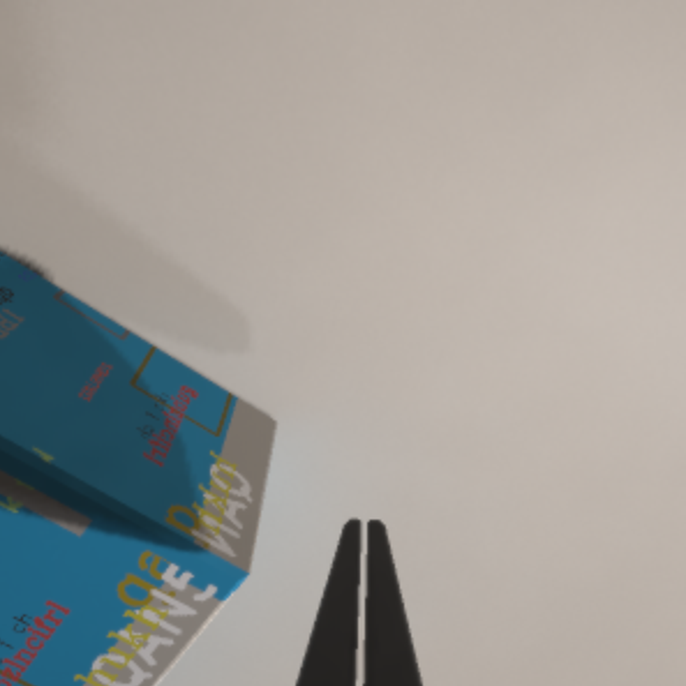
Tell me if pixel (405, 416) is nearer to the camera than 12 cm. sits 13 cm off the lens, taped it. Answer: no
